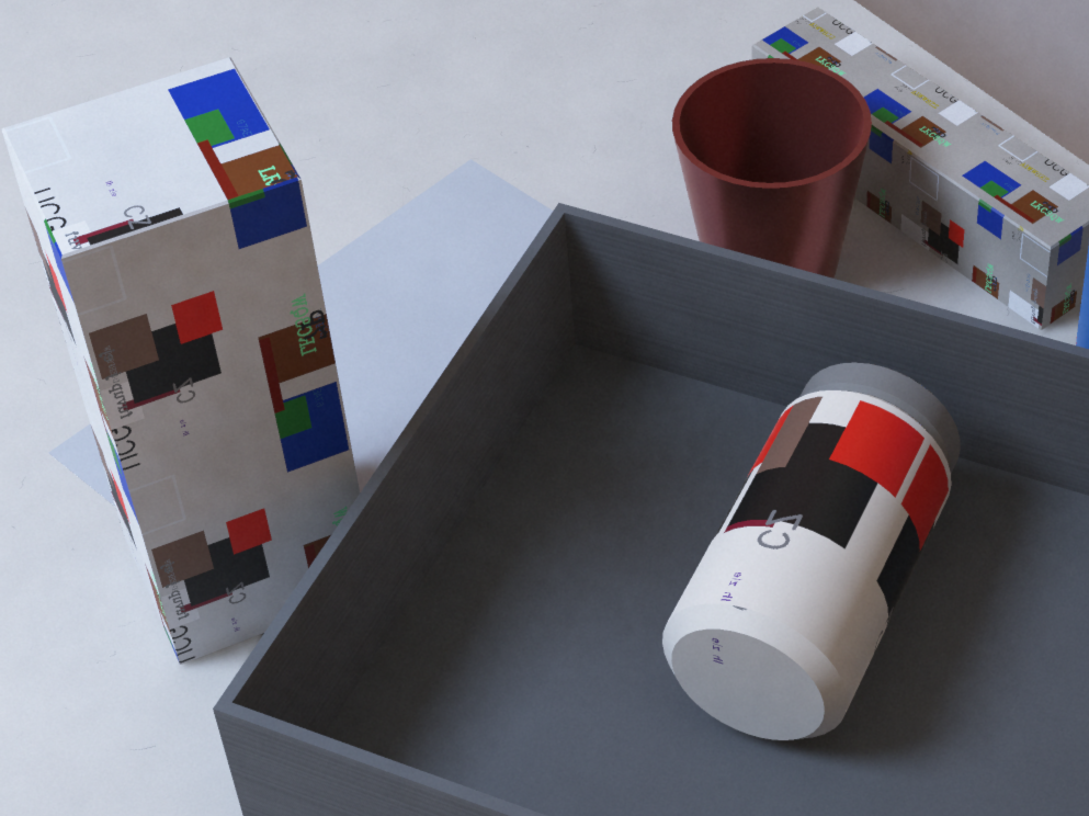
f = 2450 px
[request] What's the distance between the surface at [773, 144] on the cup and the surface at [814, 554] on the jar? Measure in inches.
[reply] 9.8 inches or so.
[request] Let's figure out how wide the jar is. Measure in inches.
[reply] 2.6 inches
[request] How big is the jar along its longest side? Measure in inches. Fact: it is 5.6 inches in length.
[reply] 5.6 inches end to end.
